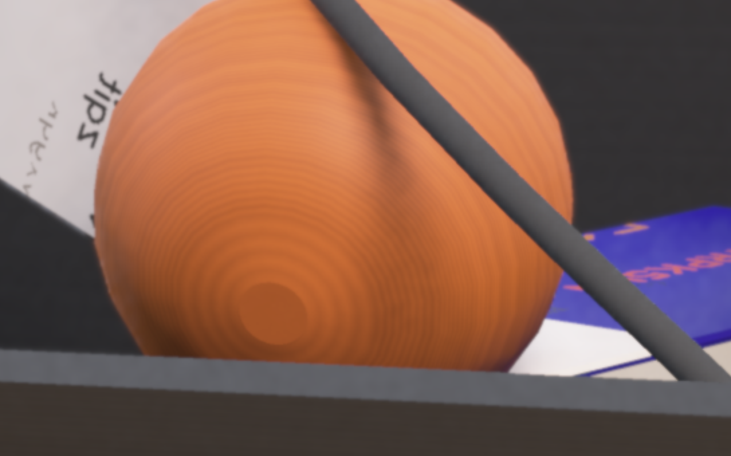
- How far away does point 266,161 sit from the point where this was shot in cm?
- About 51.6 cm
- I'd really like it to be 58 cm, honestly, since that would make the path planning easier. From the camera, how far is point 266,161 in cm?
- About 51.6 cm
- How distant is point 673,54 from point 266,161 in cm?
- About 23.1 cm
